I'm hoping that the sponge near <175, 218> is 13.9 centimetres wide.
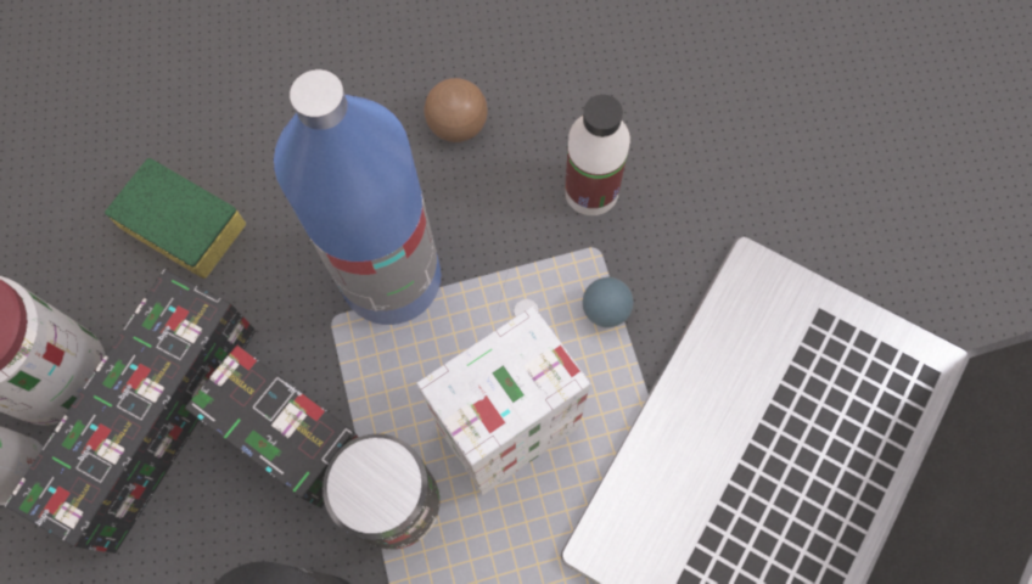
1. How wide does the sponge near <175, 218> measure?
6.6 centimetres
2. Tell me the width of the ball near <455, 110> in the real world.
5.4 centimetres
